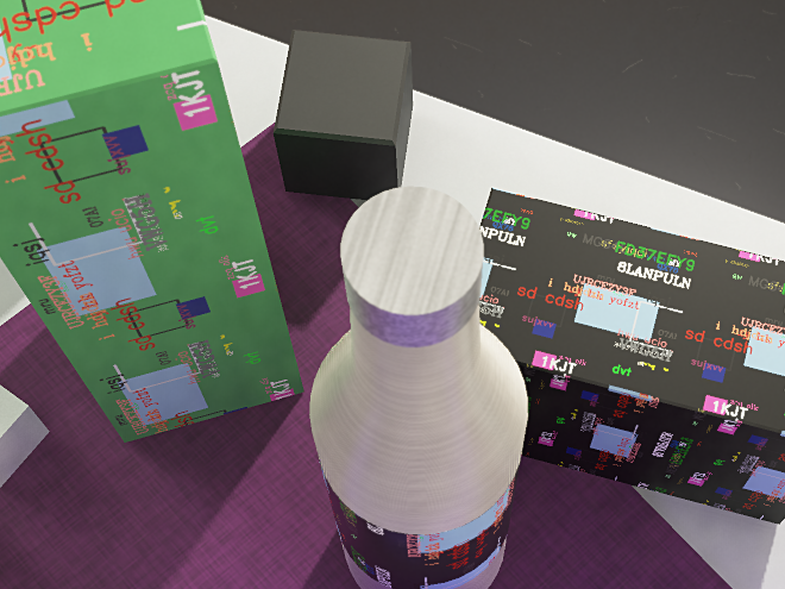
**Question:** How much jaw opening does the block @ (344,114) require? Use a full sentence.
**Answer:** The block @ (344,114) measures 5.1 centimeters across.

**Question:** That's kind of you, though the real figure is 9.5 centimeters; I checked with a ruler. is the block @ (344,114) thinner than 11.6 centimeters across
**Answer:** Yes.

